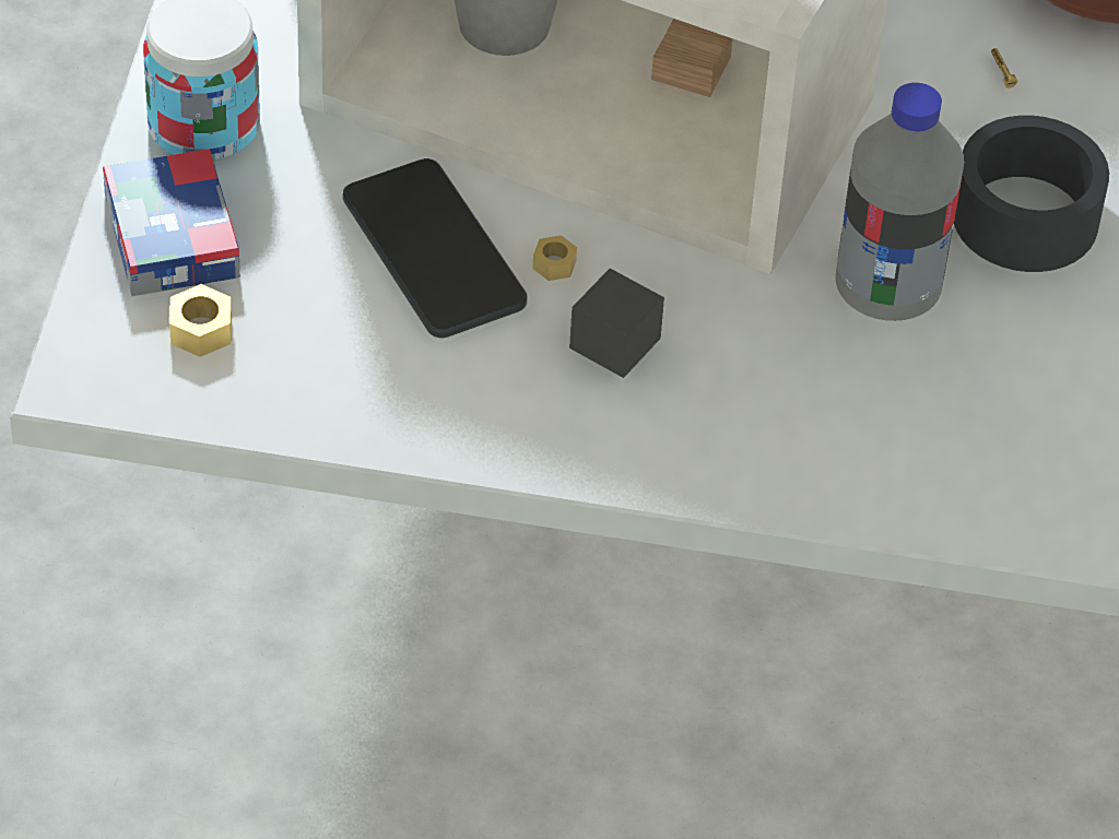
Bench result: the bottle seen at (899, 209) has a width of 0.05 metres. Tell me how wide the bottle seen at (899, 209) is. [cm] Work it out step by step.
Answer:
Actual size = 5.0 cm (given)
So the width is 5.0 cm.
